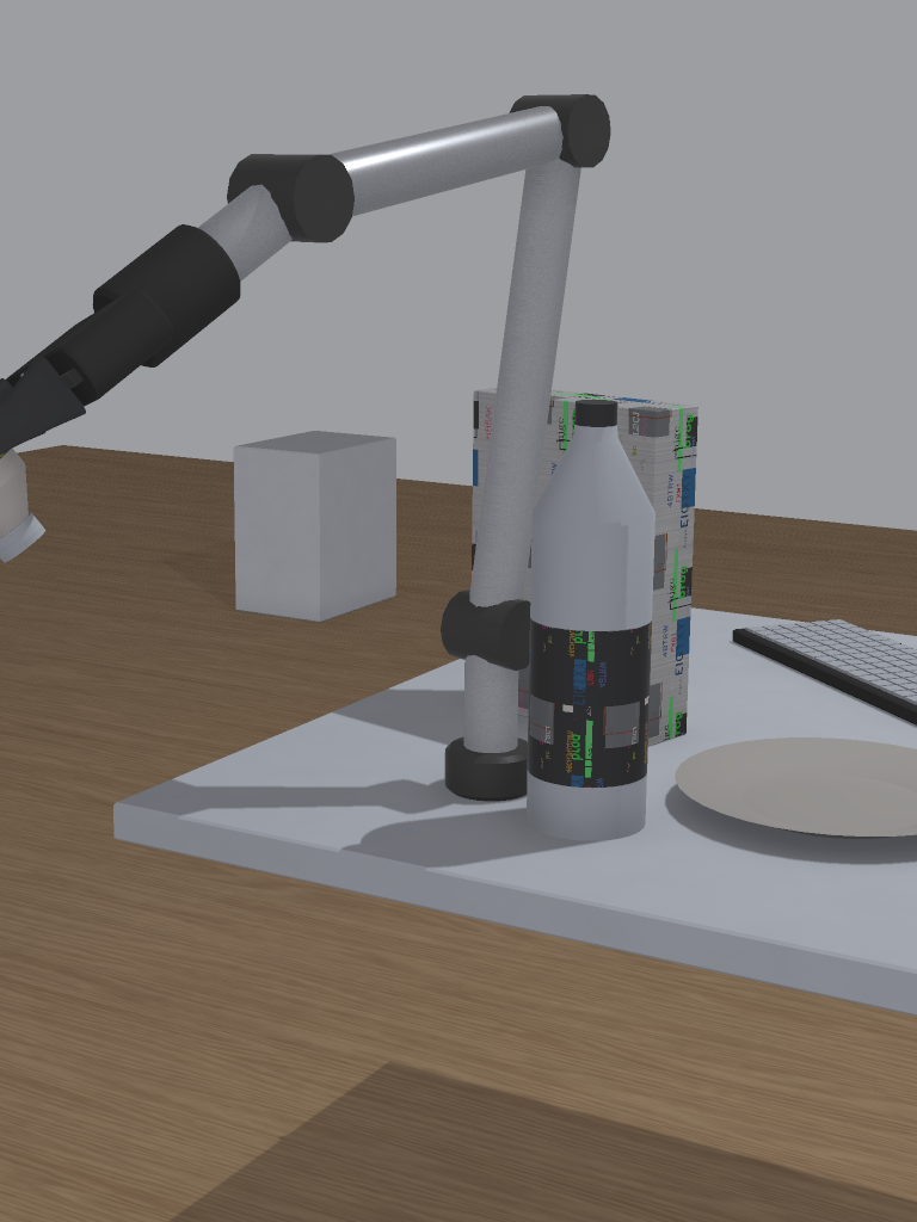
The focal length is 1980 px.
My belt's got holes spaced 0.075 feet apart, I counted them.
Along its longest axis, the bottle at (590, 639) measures 1 foot.
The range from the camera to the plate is 5.1 feet.
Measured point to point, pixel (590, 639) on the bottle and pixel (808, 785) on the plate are 0.9 feet apart.
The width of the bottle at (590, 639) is 0.3 feet.
